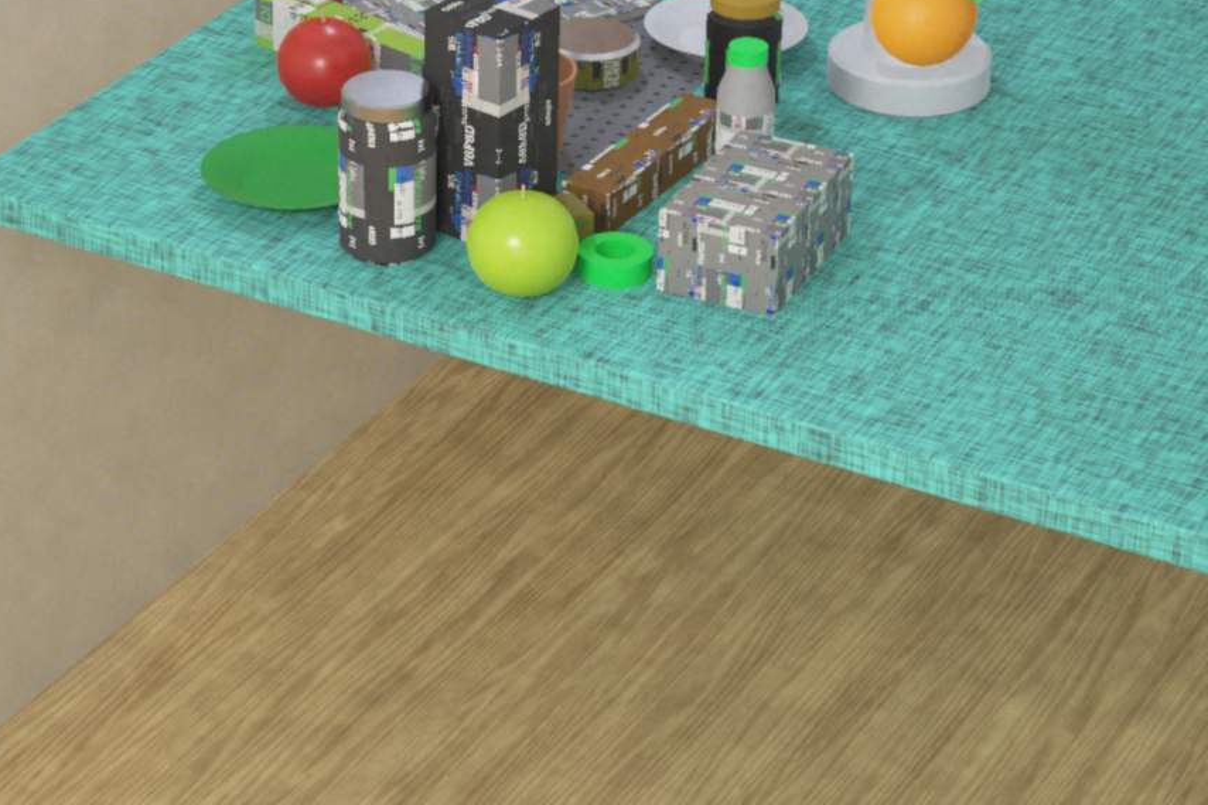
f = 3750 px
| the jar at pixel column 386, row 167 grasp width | 0.07 m. |
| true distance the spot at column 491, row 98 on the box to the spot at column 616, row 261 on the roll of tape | 0.16 m. |
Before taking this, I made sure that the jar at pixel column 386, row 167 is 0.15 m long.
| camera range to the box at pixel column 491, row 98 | 2.85 m. |
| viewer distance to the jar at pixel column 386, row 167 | 2.84 m. |
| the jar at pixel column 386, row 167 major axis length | 0.15 m. |
